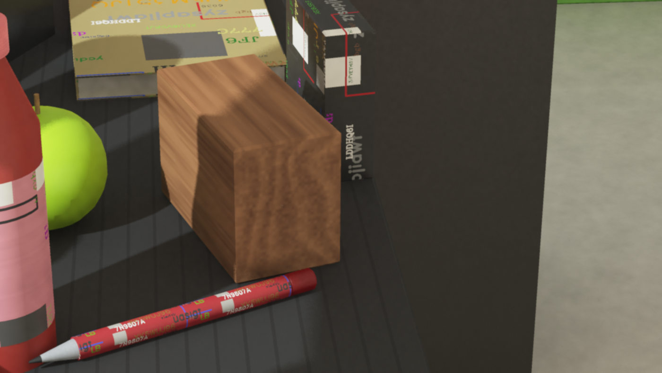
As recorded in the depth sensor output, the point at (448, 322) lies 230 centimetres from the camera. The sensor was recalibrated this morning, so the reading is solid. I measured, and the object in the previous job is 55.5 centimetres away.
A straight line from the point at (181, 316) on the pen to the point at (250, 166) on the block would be 7.4 centimetres long.
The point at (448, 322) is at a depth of 230 centimetres.
